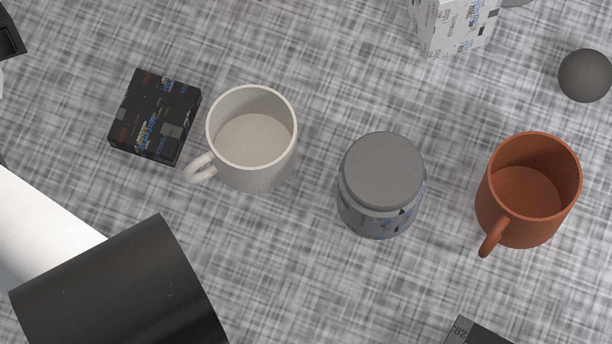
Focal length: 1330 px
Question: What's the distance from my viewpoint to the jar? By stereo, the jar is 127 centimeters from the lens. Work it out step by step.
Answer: Depth ≈ 127.0 cm, as given
No estimate is needed, so the answer is 127.0 cm.
